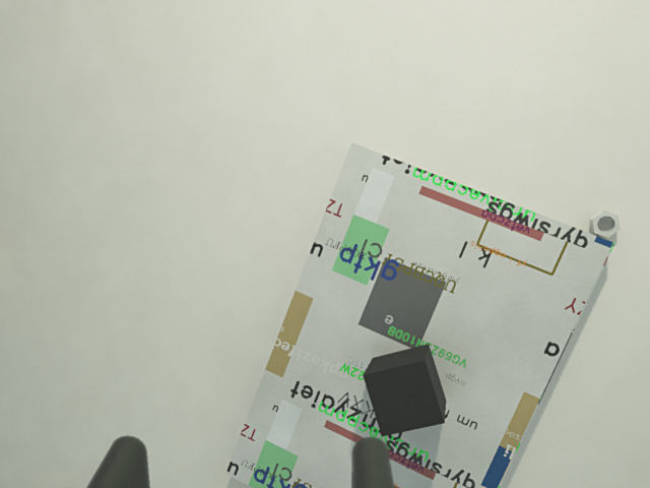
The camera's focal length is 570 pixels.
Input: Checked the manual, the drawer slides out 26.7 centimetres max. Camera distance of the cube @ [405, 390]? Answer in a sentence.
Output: Along the camera's viewing axis, the cube @ [405, 390] is 29.6 centimetres out.
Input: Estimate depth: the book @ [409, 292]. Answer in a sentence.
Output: Seen from the camera, the book @ [409, 292] lies at a depth of 32.5 centimetres.
